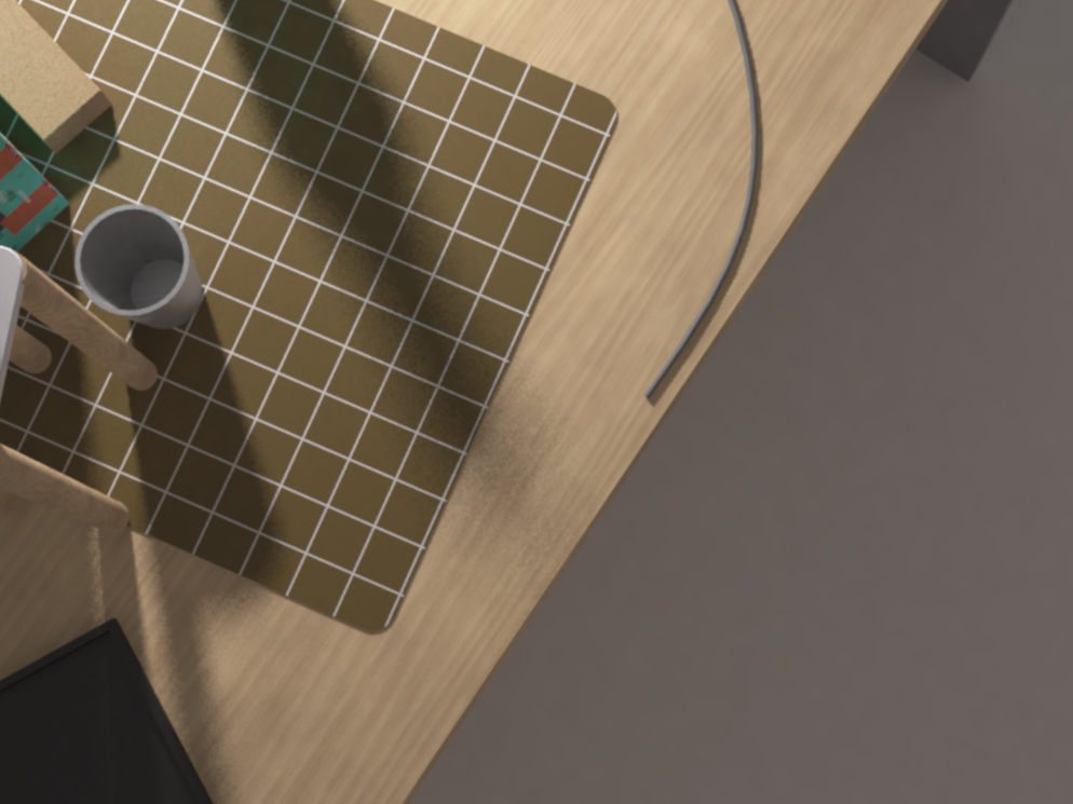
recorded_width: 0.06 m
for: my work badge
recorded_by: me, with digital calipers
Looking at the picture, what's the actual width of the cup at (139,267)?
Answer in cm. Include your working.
Distance ~ 128.4 cm
Edge pixels: (79, 240), (200, 284)
Size in pixels = sqrt((200 - 79)**2 + (284 - 240)**2) = 129 px
Focal length ~ 2160 px
True size = distance * size in pixels / focal length = 128.4 * 129 / 2160 = 7.7 cm
